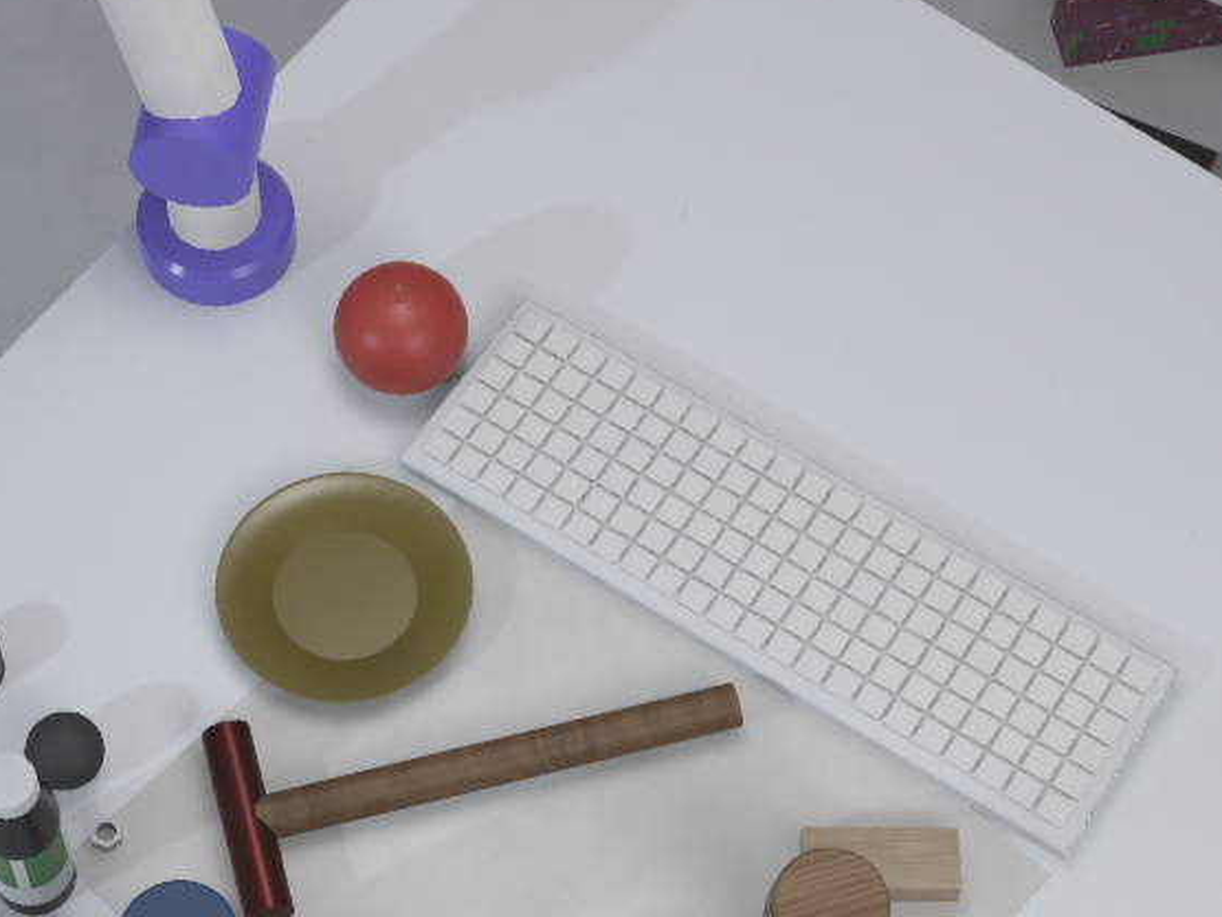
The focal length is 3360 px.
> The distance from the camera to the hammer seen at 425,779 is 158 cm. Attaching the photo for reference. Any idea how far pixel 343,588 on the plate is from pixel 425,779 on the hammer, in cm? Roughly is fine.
12
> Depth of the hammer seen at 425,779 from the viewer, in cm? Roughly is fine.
158
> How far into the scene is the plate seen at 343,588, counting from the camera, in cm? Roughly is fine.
165
